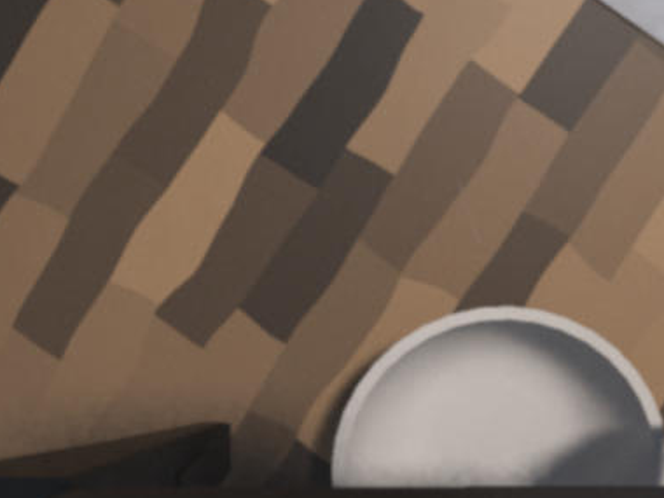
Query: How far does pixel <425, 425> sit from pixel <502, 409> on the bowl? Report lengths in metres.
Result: About 0.022 m apart.
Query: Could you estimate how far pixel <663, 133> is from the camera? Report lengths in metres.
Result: Maybe 0.139 m.
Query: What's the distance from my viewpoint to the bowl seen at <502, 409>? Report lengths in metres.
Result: Its depth is about 0.153 m.
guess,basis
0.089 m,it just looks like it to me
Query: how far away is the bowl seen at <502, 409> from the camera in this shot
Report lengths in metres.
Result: About 0.153 m from the camera.
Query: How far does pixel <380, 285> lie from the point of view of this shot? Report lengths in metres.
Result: About 0.159 m.
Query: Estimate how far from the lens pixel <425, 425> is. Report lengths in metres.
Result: It's roughly 0.158 m from the lens.
